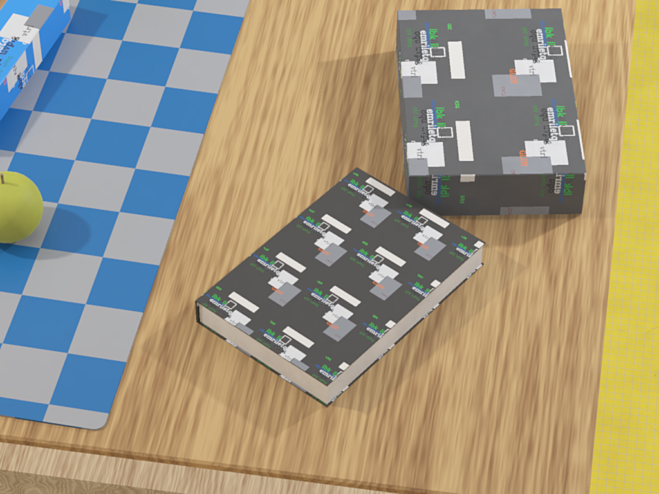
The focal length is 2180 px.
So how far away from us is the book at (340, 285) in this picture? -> about 1.75 m
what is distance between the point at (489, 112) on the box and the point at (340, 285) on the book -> about 0.22 m
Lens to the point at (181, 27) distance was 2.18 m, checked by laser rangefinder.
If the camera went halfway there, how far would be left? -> 1.09 m
